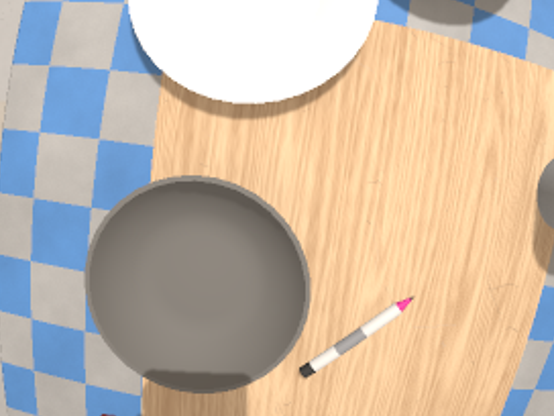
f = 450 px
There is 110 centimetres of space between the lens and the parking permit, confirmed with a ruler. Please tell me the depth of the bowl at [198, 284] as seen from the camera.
It's roughly 26.9 centimetres from the lens.
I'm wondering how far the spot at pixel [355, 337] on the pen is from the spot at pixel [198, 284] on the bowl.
Around 10.5 centimetres, point to point.
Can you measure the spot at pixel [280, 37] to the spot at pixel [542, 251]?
The distance is about 22.7 centimetres.
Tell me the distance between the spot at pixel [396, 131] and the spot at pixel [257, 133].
About 8.3 centimetres.
